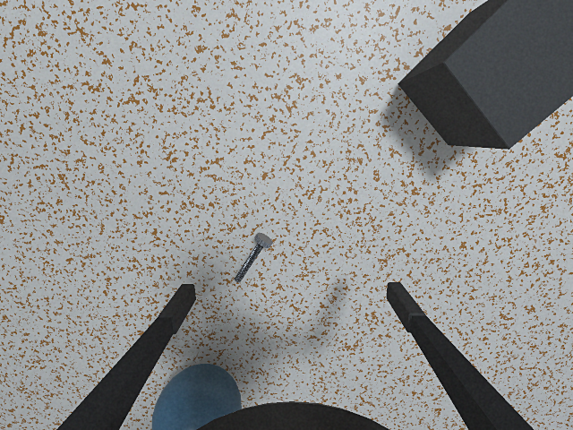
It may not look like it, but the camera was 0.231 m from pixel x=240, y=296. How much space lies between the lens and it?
0.231 m
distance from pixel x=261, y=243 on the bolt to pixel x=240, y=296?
0.061 m
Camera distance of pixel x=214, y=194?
0.206 m
